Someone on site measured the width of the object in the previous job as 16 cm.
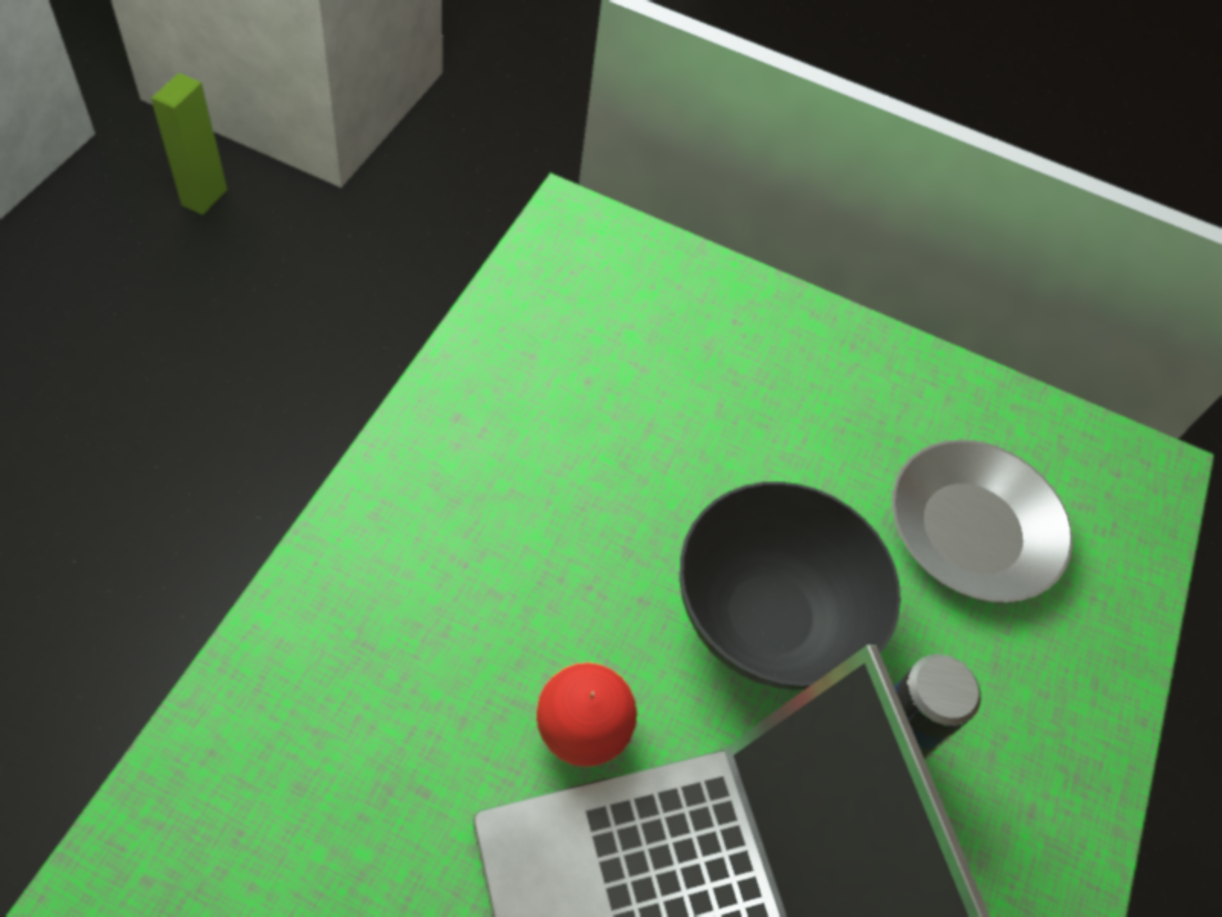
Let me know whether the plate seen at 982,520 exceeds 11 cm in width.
yes
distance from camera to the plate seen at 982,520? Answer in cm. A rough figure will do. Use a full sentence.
Seen from the camera, the plate seen at 982,520 lies at a depth of 104 cm.
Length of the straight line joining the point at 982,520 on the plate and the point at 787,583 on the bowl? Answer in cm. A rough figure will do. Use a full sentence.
A straight line from the point at 982,520 on the plate to the point at 787,583 on the bowl would be 20 cm long.
